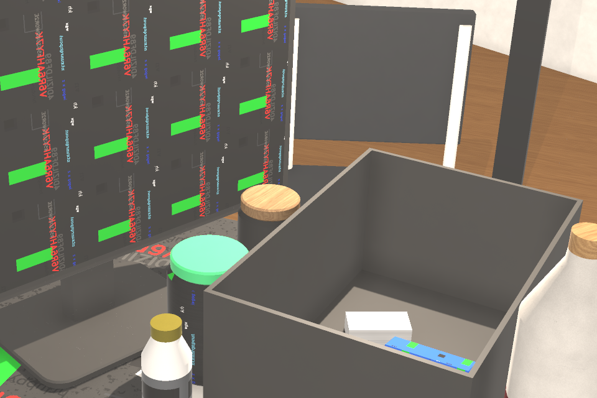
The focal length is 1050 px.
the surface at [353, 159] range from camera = 362 cm
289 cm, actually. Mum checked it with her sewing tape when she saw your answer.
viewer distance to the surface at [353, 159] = 289 cm
